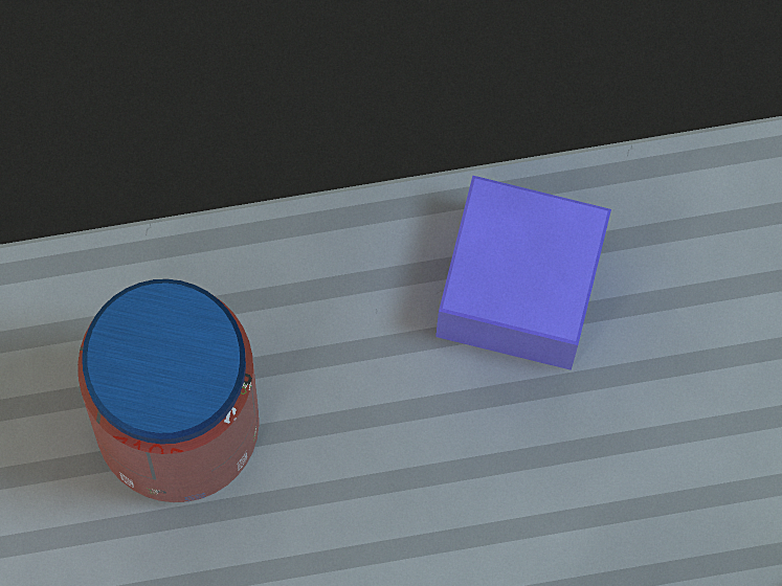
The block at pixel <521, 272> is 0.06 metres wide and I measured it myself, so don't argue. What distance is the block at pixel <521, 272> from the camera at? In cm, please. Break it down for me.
Real size ≈ 6.0 cm (given)
Endpoints: (452, 255), (590, 289)
Apparent size = √((590 - 452)² + (289 - 255)²) = 142 px
Focal length ≈ 4550 px
Distance = focal length × real size / apparent size = 4550 × 6.0 / 142 = 192.3 cm
